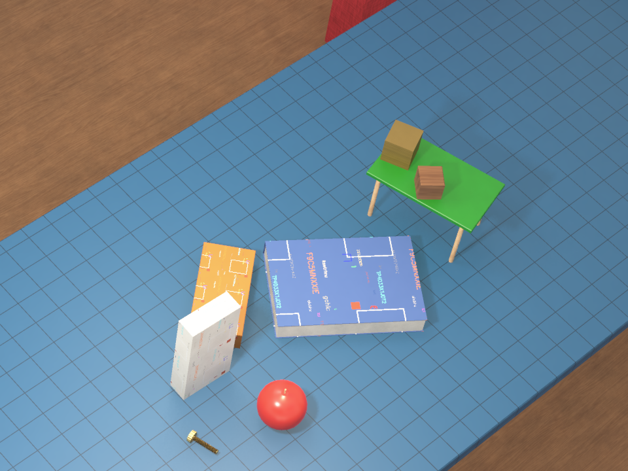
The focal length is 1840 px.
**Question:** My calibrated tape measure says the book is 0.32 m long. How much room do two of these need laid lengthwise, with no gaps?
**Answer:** 0.64 m

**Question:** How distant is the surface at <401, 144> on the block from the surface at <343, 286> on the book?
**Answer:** 0.32 m

